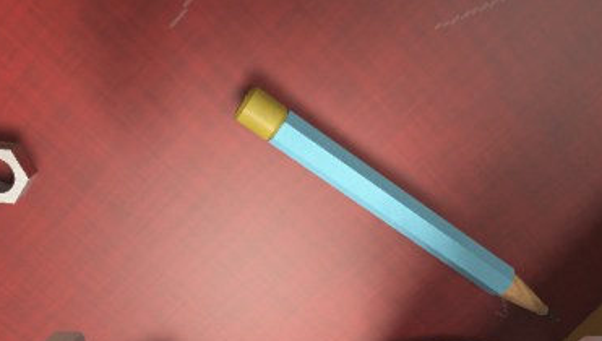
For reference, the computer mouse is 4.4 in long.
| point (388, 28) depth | 5.4 in |
